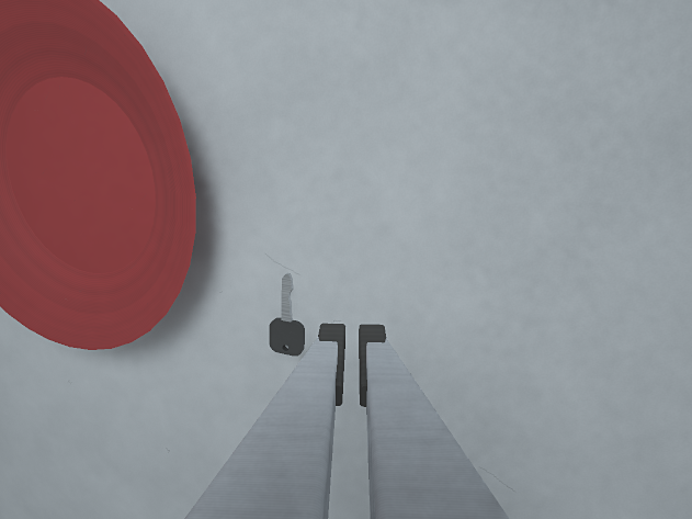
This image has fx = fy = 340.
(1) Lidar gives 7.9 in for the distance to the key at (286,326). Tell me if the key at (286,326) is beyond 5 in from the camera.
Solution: Yes.
